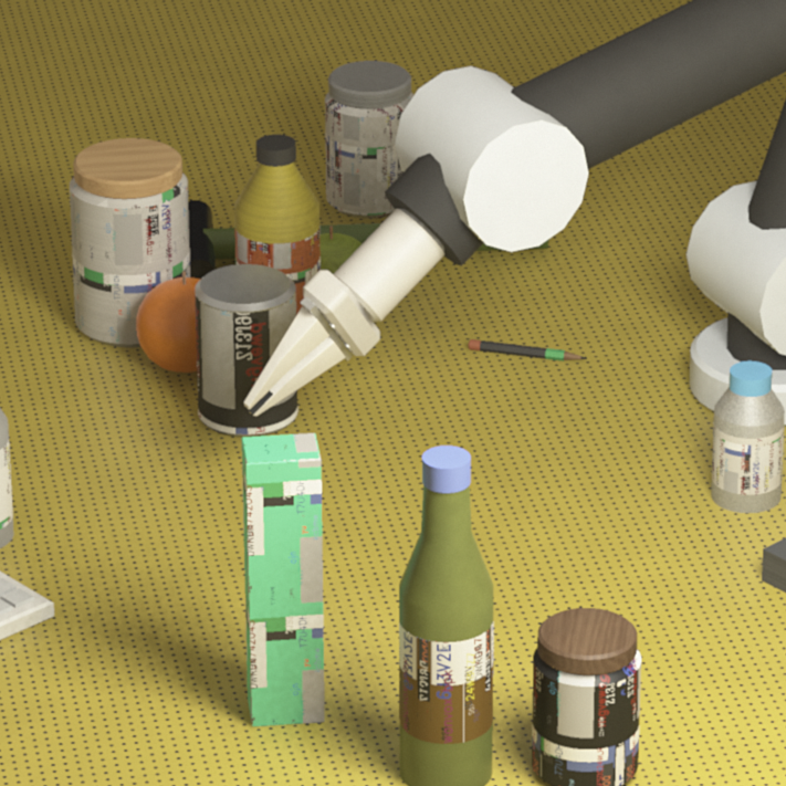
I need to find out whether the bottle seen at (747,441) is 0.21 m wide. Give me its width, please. 0.05 m
